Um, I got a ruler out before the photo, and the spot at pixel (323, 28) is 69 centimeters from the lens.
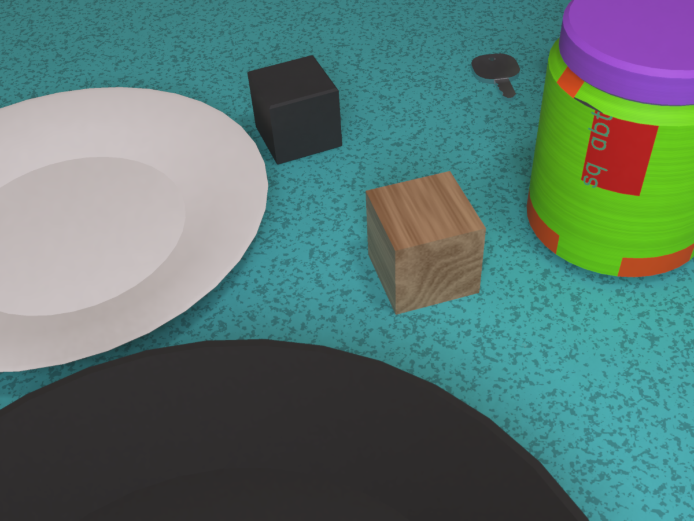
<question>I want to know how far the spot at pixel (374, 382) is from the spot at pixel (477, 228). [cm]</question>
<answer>11.6 cm</answer>
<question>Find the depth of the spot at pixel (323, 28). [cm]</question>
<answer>69 cm</answer>
